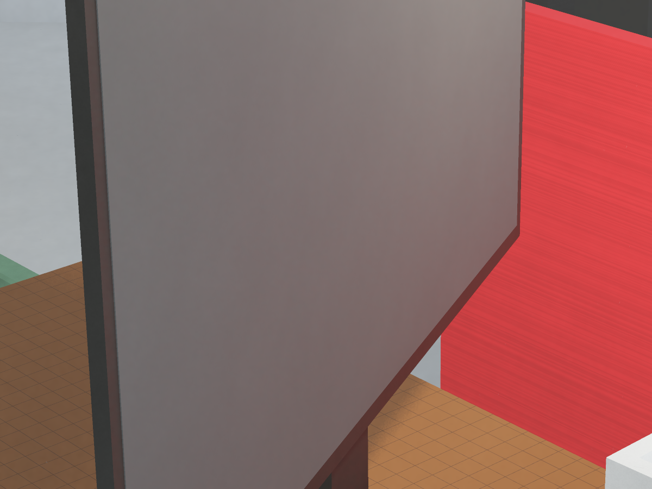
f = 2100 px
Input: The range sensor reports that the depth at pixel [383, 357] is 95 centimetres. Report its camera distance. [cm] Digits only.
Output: 95
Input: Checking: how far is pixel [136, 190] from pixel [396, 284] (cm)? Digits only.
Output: 28.5
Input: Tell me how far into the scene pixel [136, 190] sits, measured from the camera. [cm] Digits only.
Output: 68.6
